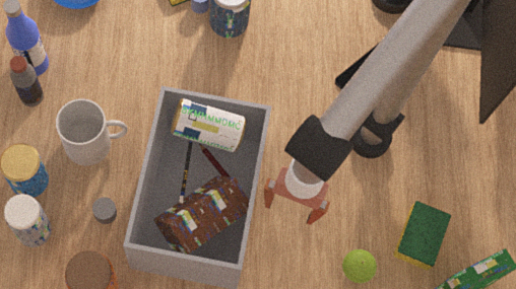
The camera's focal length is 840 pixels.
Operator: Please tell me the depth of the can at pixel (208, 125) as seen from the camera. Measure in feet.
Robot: 4.8
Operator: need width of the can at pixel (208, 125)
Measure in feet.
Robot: 0.2
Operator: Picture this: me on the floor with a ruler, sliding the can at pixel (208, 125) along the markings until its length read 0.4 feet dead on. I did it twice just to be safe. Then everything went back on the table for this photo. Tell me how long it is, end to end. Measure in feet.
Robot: 0.4
